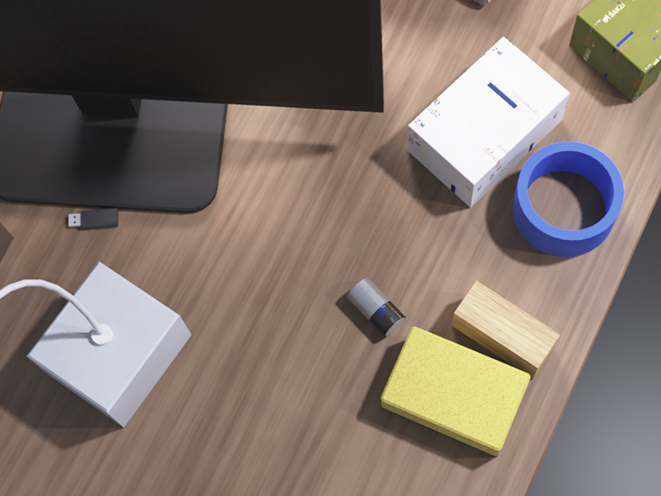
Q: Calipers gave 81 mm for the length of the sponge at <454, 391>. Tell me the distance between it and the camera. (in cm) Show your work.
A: Actual span = 8.1 cm (your figure)
Opposite edges: (394, 366), (514, 416)
Span in pixels = √((514 − 394)² + (416 − 366)²) = 130 px
Focal length ≈ 1270 px
Depth = focal length × actual span ÷ span in pixels = 1270 × 8.1 ÷ 130 = 79.1 cm
